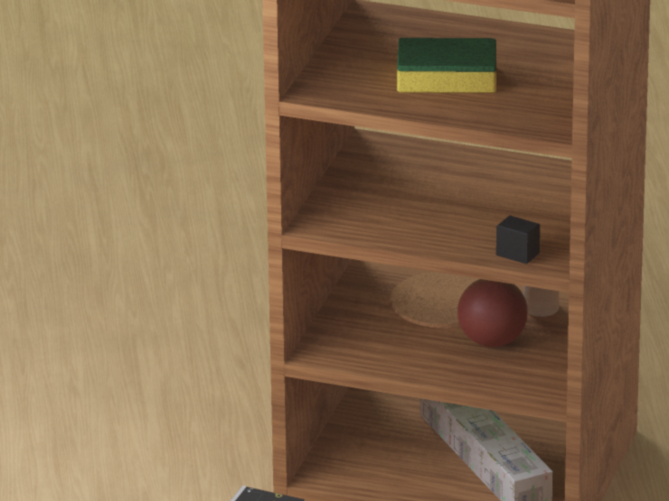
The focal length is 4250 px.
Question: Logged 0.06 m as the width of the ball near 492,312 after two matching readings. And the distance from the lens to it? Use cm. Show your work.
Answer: True size ≈ 6.0 cm (from the question)
Edge pixels: (458, 308), (526, 319)
Size in pixels = √((526 − 458)² + (319 − 308)²) = 69 px
Depth = focal length × true size / size in pixels = 4250 × 6.0 / 69 = 369.6 cm
